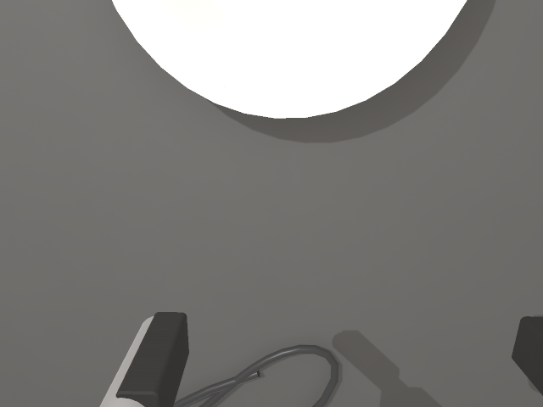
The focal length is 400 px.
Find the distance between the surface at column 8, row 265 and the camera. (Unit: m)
roughly 0.235 m
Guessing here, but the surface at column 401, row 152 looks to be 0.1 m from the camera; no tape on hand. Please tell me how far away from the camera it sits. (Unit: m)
roughly 0.208 m
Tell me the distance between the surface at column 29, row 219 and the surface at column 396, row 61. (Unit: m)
roughly 0.209 m
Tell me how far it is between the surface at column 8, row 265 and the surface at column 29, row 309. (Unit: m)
roughly 0.031 m
